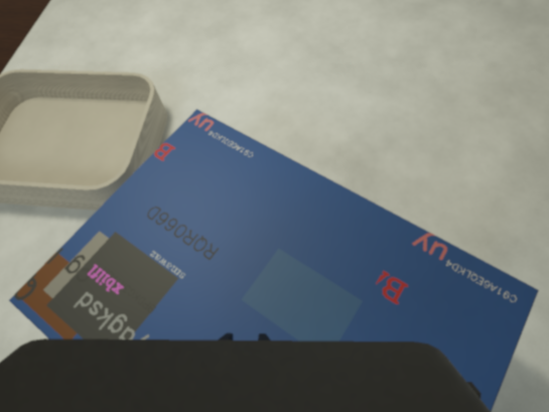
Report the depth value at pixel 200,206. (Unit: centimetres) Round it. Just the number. 23
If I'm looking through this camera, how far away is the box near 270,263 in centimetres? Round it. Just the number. 21
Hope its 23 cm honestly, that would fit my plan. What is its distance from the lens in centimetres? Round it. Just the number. 21
